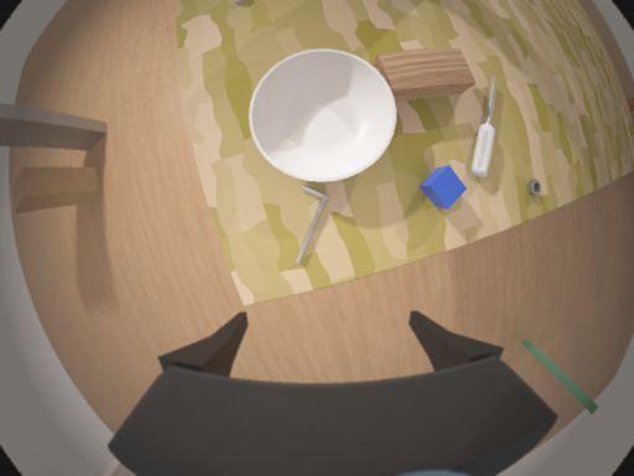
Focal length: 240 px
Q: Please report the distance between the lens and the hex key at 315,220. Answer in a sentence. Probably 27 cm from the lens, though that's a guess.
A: Relative to the camera, the hex key at 315,220 sits at a depth of 23 cm.
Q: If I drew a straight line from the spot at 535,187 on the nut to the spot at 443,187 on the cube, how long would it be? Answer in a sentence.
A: From the spot at 535,187 on the nut to the spot at 443,187 on the cube it is 17 cm.
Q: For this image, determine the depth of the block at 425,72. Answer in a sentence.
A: The block at 425,72 has a depth from the camera of 17 cm.
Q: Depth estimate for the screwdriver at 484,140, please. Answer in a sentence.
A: The camera sees the screwdriver at 484,140 at a depth of 19 cm.
